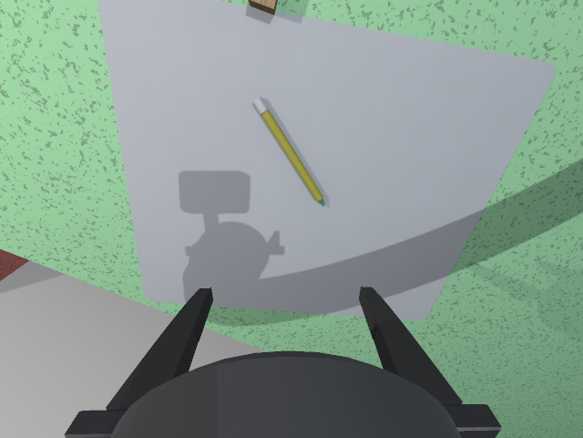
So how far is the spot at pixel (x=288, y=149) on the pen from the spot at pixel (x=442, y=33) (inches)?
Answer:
6.9 inches
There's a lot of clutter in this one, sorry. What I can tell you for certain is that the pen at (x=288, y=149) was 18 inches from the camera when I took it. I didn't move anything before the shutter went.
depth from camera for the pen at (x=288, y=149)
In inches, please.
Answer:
18 inches
